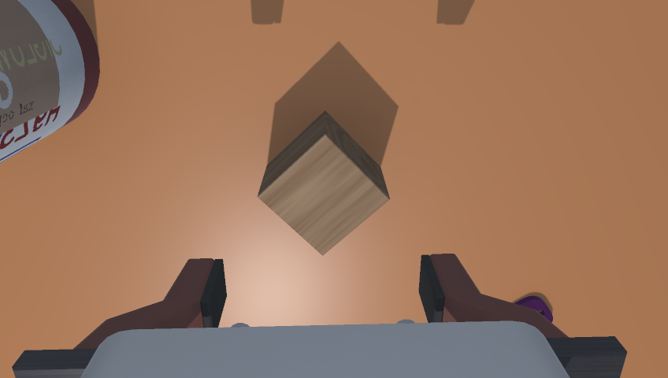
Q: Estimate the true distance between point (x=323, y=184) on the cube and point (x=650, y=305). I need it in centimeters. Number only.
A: 19.7
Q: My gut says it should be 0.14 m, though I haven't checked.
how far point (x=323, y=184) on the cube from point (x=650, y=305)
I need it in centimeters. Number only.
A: 19.7
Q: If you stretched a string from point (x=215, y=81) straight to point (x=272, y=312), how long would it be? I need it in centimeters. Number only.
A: 12.3
